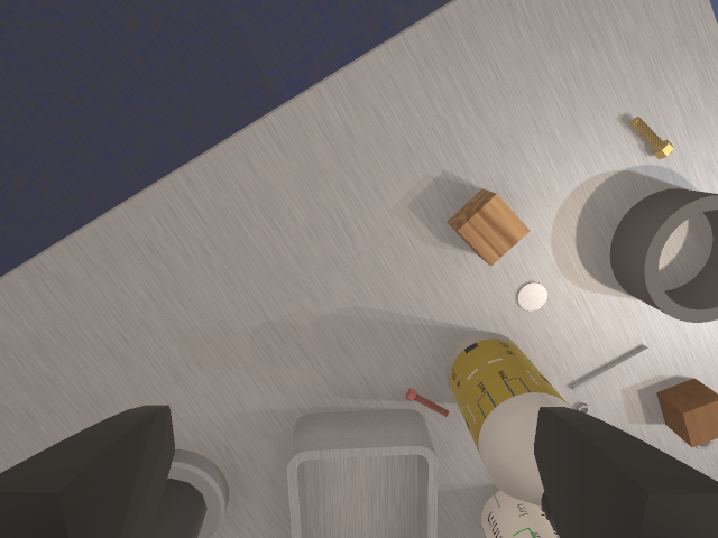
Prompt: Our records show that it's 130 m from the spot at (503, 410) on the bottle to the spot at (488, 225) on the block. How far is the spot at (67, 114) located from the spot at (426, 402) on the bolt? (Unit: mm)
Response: 915 millimetres

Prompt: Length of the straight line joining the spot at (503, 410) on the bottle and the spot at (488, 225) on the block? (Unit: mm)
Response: About 130 millimetres, going by the photo. Is 130 m a typo?

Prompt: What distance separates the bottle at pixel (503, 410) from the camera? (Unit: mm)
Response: 318 millimetres

